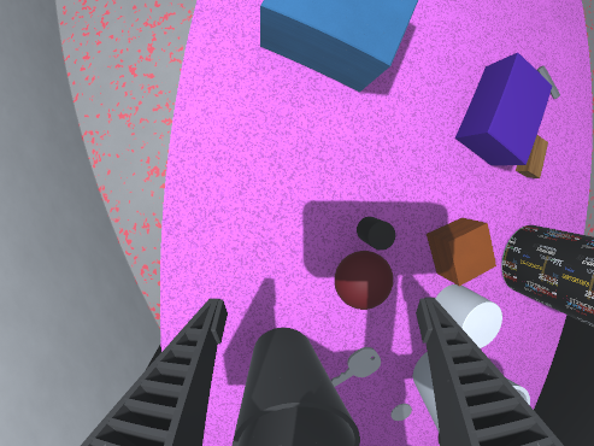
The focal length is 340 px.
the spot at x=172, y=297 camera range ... 250 mm.
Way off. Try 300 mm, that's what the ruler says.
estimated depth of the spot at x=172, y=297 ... 300 mm.
